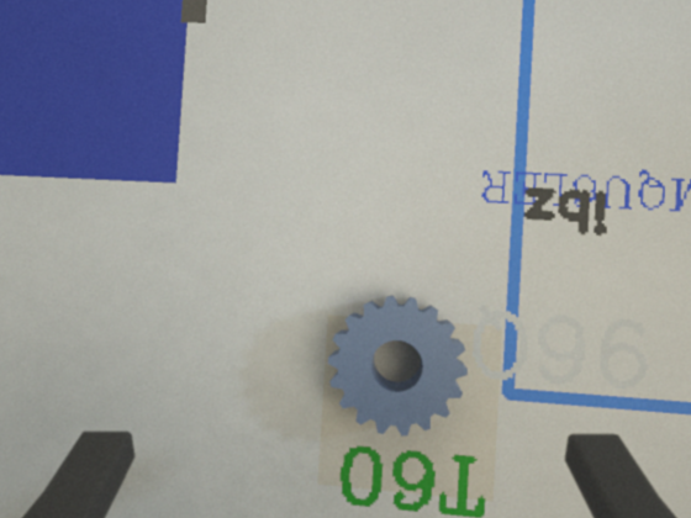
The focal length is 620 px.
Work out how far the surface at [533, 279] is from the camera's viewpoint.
19.1 cm
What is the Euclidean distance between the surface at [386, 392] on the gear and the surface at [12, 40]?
17.3 cm
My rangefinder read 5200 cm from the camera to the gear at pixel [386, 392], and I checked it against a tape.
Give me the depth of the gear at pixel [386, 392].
About 17.5 cm, going by the photo. Is 5200 cm a typo?
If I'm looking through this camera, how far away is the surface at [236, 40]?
20.3 cm
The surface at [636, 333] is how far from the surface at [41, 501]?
16.4 cm
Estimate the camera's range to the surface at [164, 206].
20.3 cm
